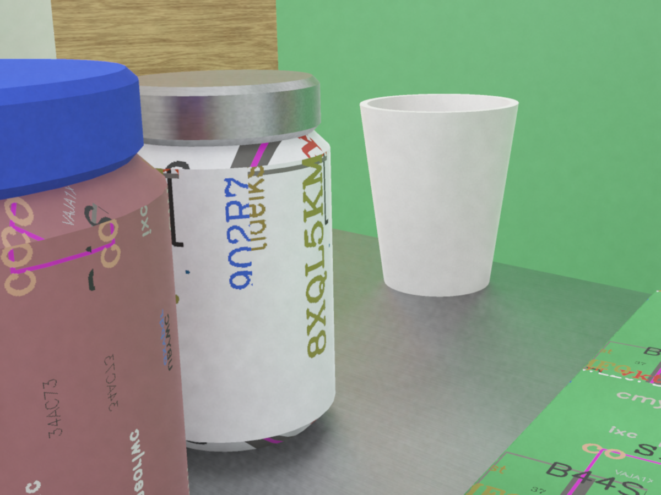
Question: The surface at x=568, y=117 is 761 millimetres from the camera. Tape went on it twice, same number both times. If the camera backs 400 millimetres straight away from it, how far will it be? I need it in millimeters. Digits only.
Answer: 1161

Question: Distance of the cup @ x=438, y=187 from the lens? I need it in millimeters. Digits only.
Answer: 360

